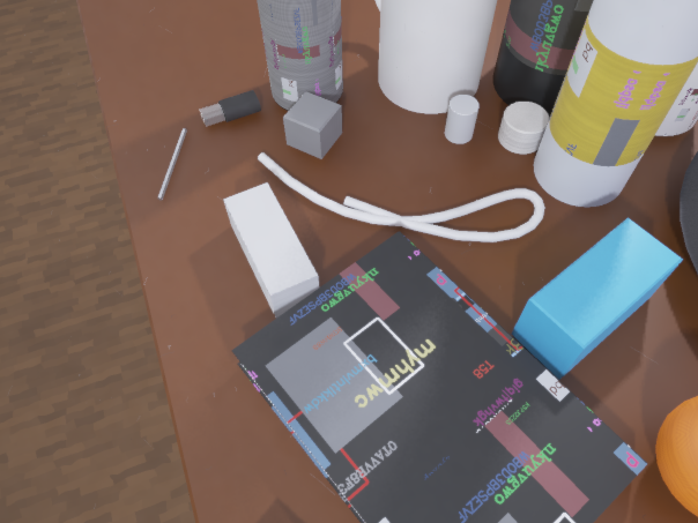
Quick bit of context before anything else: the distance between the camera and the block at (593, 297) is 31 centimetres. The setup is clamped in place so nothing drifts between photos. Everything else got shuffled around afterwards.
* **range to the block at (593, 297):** 31 centimetres
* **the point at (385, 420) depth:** 30.3 centimetres
